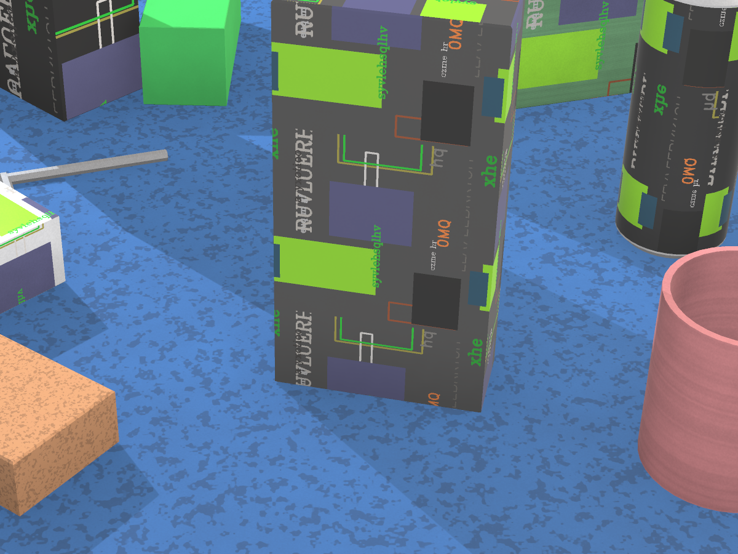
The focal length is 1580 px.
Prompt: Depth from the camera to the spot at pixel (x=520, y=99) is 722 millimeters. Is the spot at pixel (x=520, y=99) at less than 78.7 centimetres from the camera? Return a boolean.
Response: true

